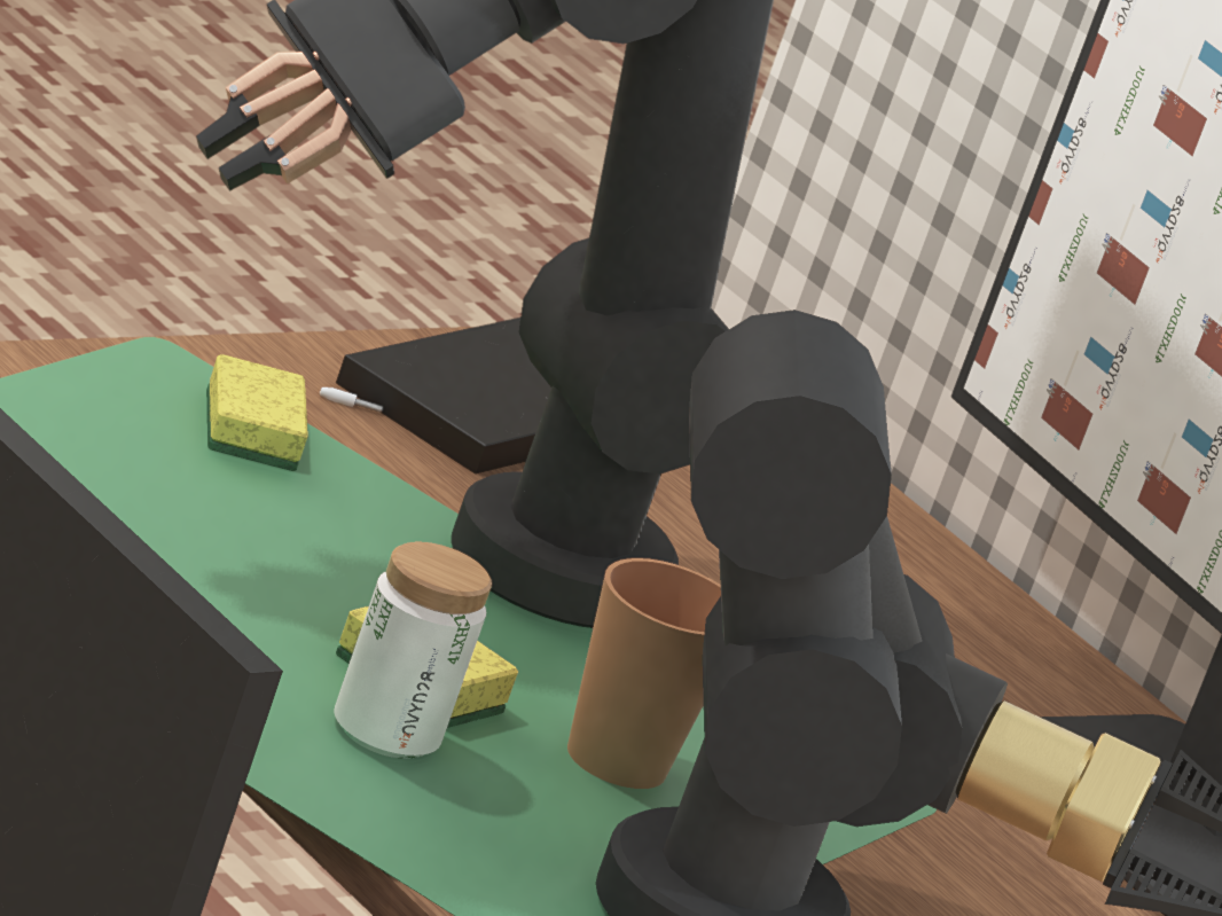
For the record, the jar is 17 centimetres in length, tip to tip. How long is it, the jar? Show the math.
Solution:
Physical size ~ 17.0 cm, as given
So the length is 17.0 cm.
